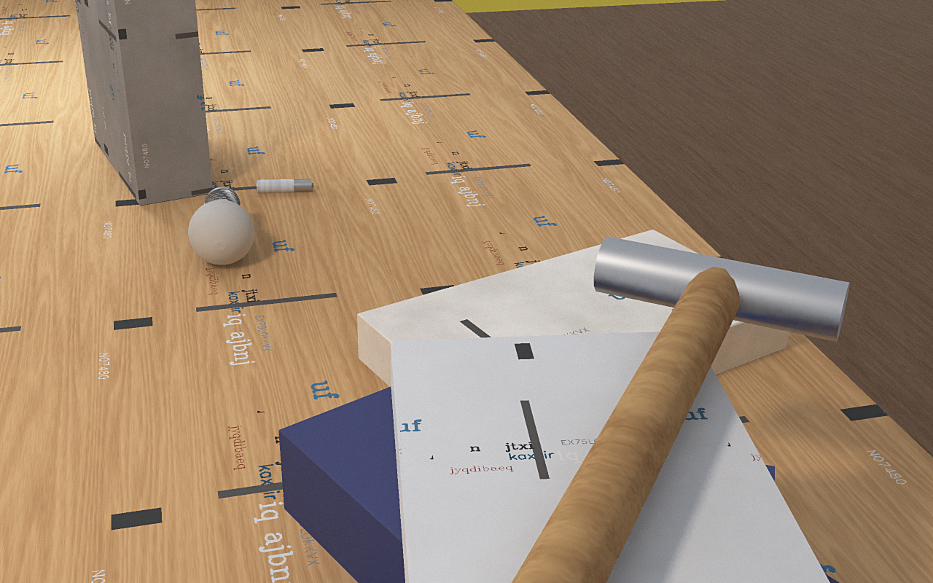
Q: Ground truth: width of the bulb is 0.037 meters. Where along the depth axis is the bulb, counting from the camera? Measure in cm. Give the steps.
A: Actual size: about 3.7 cm (as stated)
Endpoints: (197, 210), (250, 247)
Size in the image = sqrt((250 - 197)^2 + (247 - 210)^2) = 65 px
Focal length: about 1150 px
Distance = focal length * actual size / size in the image = 1150 * 3.7 / 65 = 65.5 cm
